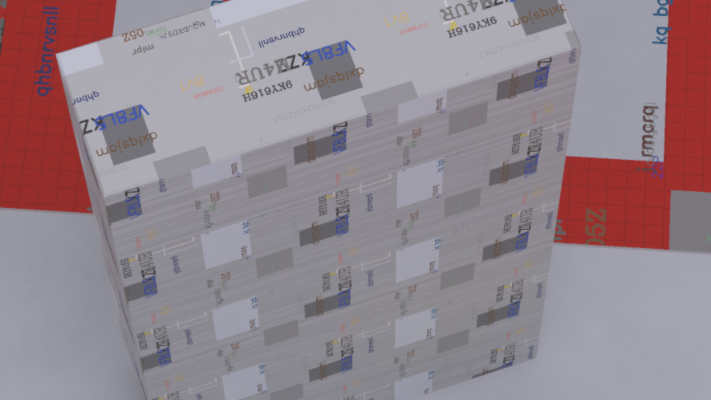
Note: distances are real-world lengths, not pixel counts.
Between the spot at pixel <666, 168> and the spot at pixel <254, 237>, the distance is 1216 millimetres.
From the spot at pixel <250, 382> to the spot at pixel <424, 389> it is 115 millimetres.
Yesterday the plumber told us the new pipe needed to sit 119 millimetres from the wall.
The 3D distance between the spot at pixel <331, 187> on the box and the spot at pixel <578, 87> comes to 1246 millimetres.
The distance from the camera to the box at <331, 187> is 1040 millimetres.
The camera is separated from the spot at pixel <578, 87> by 2268 millimetres.
